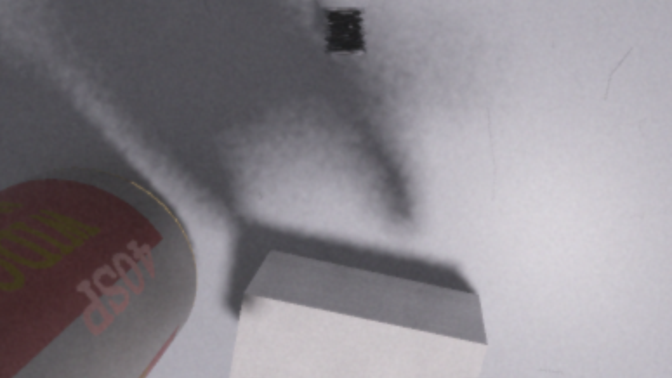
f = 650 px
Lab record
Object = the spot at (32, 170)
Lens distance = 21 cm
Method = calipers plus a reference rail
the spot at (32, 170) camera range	21 cm
